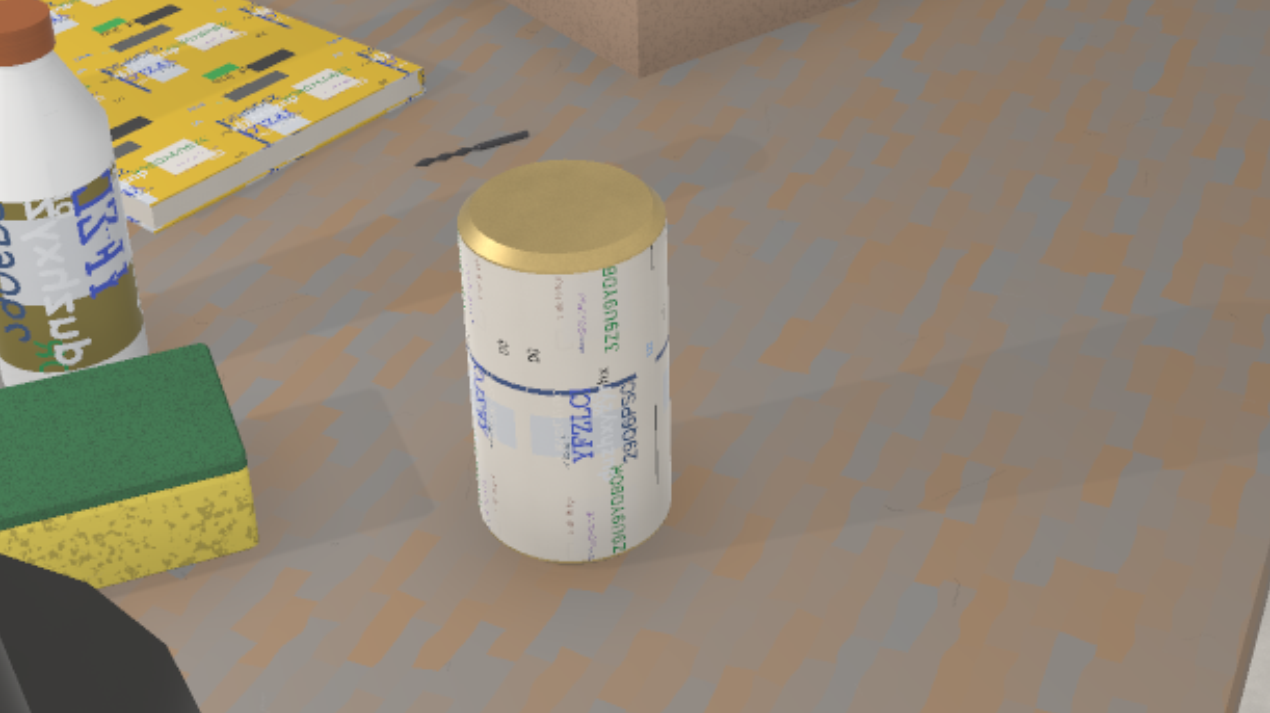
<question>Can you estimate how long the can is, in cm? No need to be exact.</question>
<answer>About 13 centimetres, I think.</answer>
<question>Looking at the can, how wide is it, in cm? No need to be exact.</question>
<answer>6 centimetres or so.</answer>
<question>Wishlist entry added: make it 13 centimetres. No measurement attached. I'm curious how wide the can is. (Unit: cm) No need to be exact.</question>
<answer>I'd estimate 6 centimetres.</answer>
